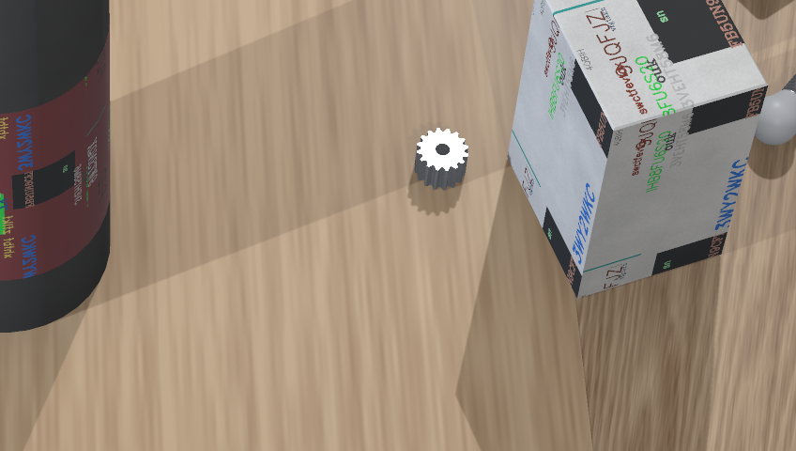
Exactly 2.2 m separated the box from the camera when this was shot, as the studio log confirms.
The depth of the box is 2.2 m.
